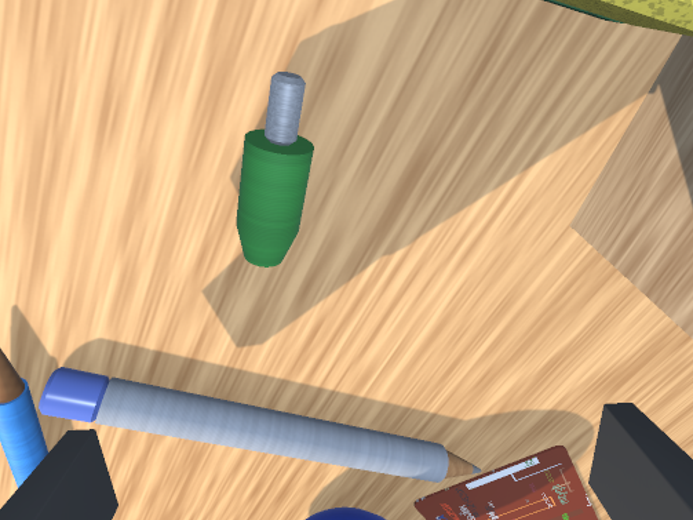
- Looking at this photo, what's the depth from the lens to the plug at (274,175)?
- 7.3 cm.
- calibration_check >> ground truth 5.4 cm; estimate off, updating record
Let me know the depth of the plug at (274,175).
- It's 5.4 cm away.
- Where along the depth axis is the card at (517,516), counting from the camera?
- The depth is 12.6 cm.
